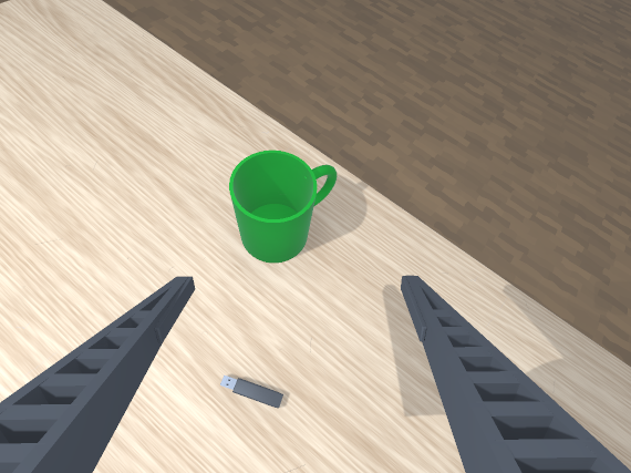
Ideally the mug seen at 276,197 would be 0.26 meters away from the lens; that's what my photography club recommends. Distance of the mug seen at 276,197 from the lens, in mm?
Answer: 343mm
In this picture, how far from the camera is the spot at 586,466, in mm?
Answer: 60mm
